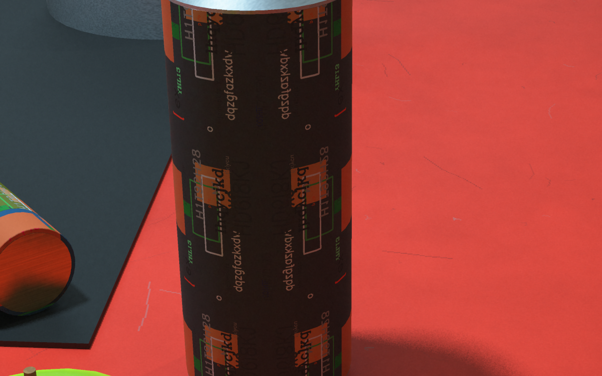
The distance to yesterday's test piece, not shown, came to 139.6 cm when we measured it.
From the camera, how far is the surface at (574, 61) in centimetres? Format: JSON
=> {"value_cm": 64.5}
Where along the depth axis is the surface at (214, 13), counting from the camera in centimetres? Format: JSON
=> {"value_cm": 30.8}
